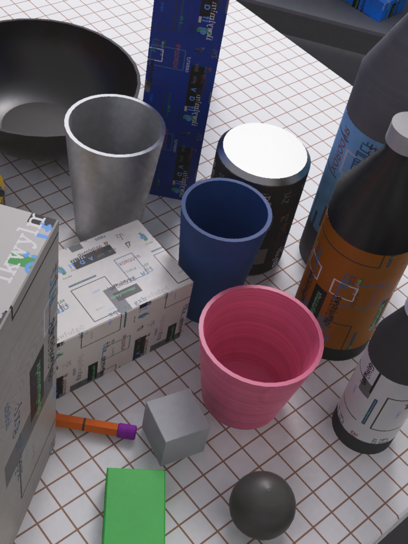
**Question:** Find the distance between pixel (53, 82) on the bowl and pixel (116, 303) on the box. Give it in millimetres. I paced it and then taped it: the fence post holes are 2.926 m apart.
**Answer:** around 335 millimeters

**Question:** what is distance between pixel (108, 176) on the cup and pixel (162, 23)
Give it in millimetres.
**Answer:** around 122 millimeters

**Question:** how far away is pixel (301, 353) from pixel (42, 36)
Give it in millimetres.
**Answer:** around 428 millimeters

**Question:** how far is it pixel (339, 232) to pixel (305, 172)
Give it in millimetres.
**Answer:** around 83 millimeters

